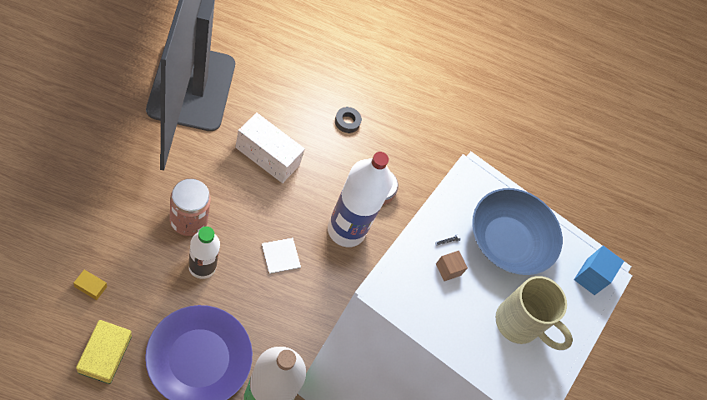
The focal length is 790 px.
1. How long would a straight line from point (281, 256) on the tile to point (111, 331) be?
379 mm
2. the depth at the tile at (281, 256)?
1688 mm
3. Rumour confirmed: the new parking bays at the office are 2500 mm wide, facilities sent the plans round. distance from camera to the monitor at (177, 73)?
1472 mm
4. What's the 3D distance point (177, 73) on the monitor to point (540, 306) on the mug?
788 mm
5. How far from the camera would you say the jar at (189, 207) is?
1571 mm
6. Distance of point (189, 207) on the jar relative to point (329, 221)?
317 mm
